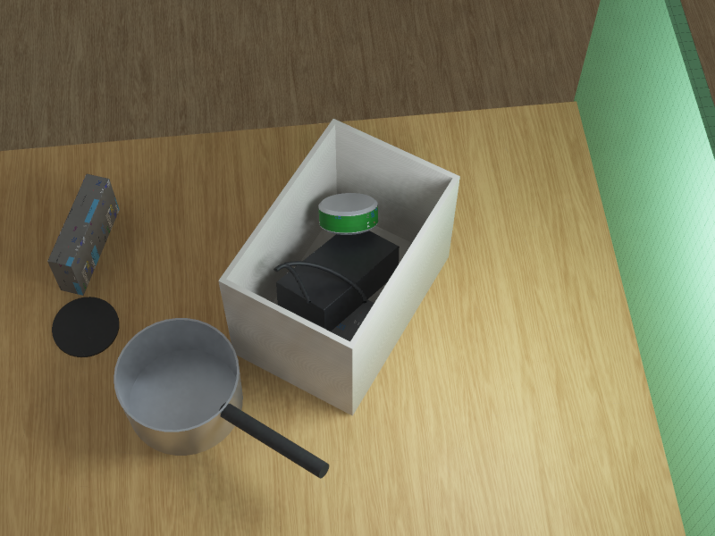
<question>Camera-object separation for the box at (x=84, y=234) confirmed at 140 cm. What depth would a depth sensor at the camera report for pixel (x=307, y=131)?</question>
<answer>157 cm</answer>
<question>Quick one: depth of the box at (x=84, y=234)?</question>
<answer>140 cm</answer>
